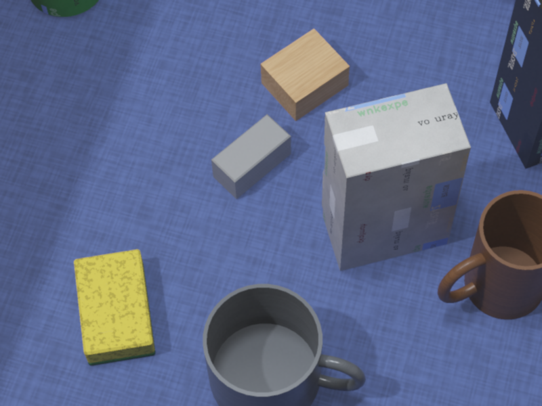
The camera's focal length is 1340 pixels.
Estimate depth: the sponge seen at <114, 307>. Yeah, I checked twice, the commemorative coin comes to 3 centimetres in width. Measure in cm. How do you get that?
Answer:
Real size ≈ 5.7 cm
Opposite edges: (79, 312), (148, 302)
Size in pixels = sqrt((148 - 79)^2 + (312 - 302)^2) = 70 px
Distance from the camera = focal length * real size / size in pixels = 1340 * 5.7 / 70 = 109.1 cm
